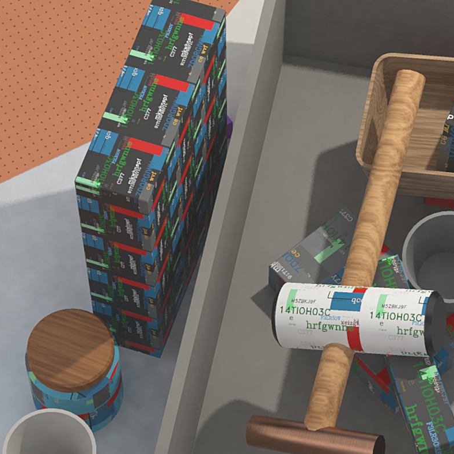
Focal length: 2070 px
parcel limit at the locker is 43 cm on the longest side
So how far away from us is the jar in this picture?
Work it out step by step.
Actual size ~ 7.6 cm
Edge pixels: (28, 376), (120, 365)
Apparent size = sqrt((120 - 28)**2 + (376 - 365)**2) = 93 px
Depth = focal length * actual size / apparent size = 2070 * 7.6 / 93 = 169.2 cm
